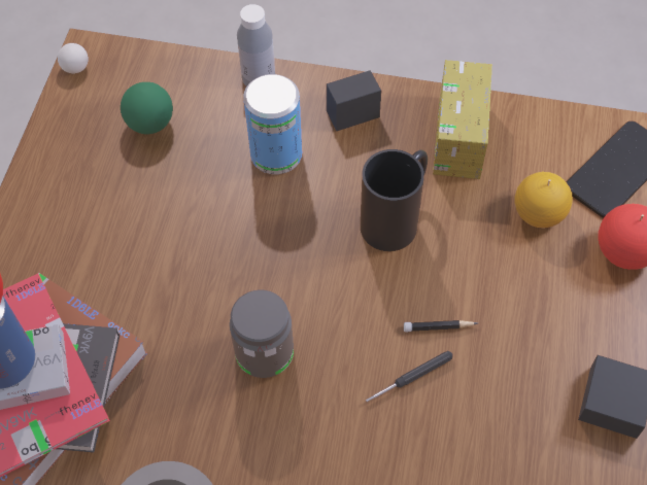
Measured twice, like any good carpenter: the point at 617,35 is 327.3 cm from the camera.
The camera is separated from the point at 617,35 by 327.3 cm.
